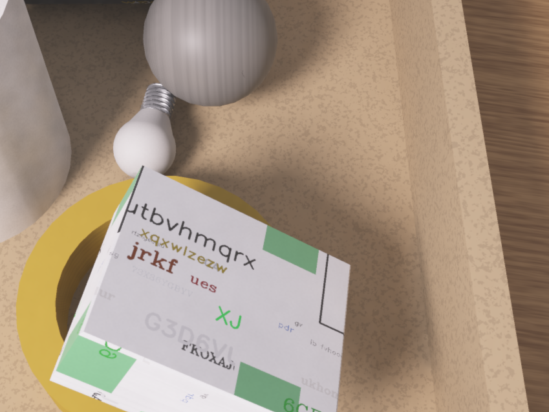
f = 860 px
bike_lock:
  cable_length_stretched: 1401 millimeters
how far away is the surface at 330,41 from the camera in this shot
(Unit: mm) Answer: 415
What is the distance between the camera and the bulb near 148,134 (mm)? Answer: 356
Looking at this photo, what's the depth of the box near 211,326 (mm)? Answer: 260
